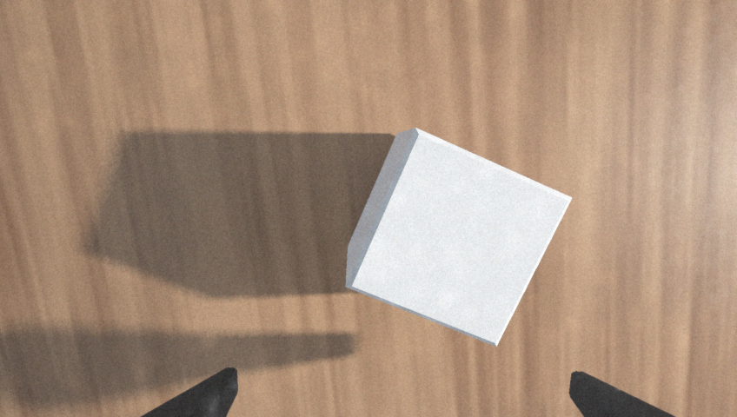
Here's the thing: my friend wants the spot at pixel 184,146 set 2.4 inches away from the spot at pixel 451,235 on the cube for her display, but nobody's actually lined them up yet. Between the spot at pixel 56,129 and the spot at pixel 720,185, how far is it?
Approx. 8.2 inches.
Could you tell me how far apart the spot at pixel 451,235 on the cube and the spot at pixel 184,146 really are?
Approx. 3.3 inches.
